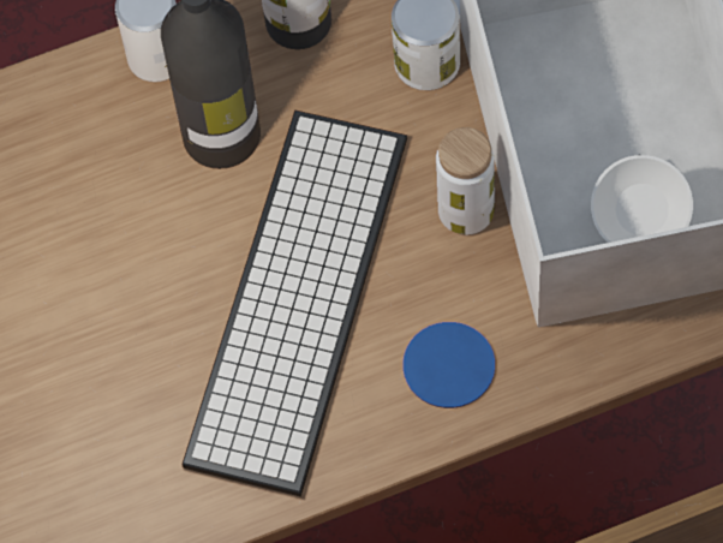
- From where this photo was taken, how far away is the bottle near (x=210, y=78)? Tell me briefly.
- Around 2.92 m.
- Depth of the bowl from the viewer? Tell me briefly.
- Roughly 3.02 m.
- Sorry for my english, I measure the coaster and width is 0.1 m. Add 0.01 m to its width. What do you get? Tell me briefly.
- Going by the figure you gave, it's 0.11 m.
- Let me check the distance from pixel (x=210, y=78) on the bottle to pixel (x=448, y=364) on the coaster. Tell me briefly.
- It comes to 0.41 m.
